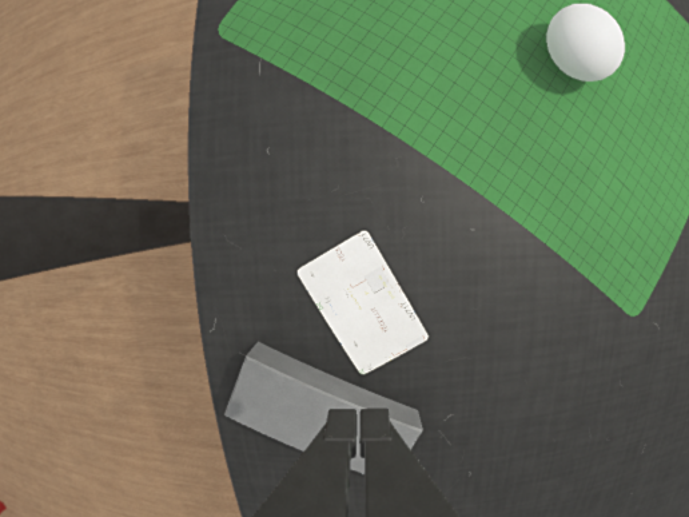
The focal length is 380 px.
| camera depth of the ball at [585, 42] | 6.8 in. |
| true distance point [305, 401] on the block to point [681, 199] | 13.4 in. |
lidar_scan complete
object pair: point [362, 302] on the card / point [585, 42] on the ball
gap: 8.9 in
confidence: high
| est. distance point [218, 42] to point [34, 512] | 87.3 in. |
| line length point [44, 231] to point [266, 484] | 13.3 in. |
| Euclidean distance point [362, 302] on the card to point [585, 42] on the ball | 8.9 in. |
